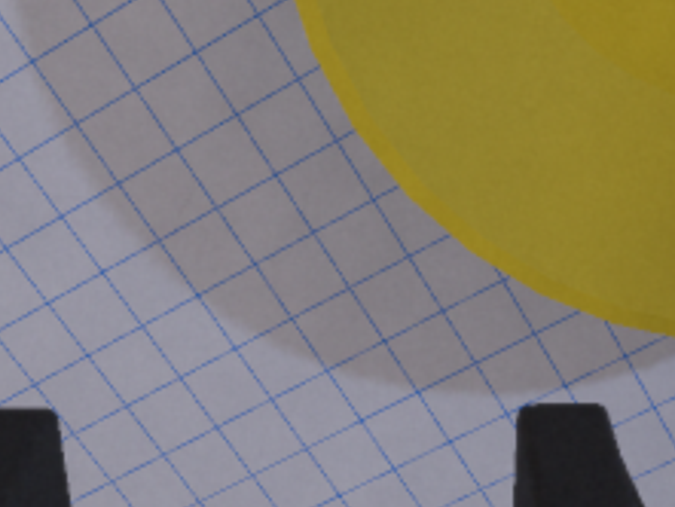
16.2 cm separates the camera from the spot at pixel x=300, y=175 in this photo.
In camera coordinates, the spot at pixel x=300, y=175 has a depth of 16.2 cm.
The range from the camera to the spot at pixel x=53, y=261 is 16.9 cm.
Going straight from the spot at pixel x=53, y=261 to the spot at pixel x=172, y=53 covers 3.3 cm.
